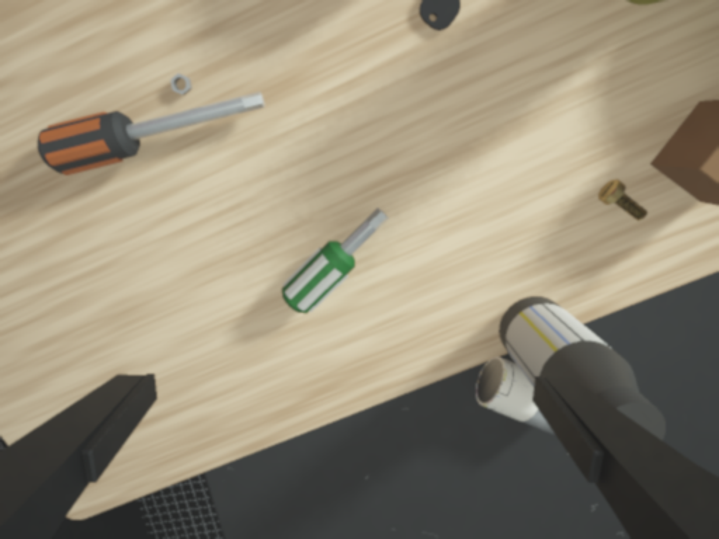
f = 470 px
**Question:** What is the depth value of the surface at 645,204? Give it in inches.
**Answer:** 11.4 inches

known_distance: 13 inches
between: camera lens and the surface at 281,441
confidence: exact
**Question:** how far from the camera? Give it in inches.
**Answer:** 13 inches

